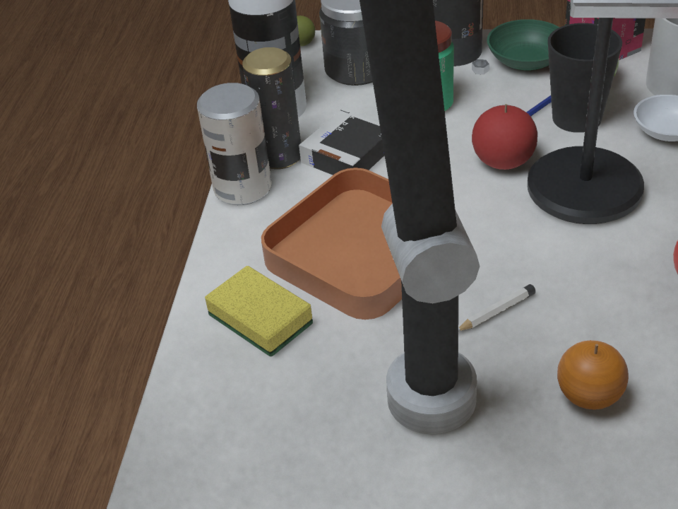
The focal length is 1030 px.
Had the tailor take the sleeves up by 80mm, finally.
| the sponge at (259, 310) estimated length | 92mm |
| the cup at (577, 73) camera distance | 1129mm |
